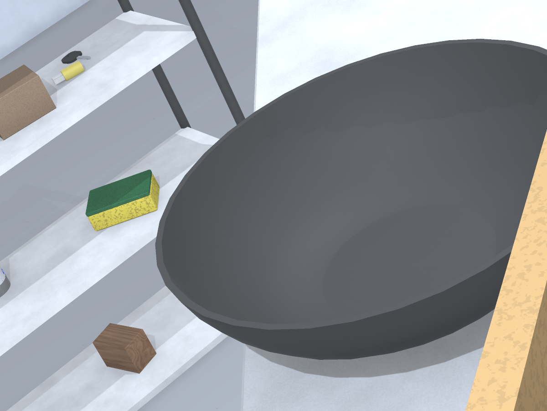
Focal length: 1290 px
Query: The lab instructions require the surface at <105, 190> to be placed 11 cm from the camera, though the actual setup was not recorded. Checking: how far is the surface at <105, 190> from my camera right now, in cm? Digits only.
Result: 183.4
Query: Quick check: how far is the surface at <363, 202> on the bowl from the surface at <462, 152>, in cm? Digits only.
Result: 5.2
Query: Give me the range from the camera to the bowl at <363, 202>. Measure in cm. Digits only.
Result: 60.9
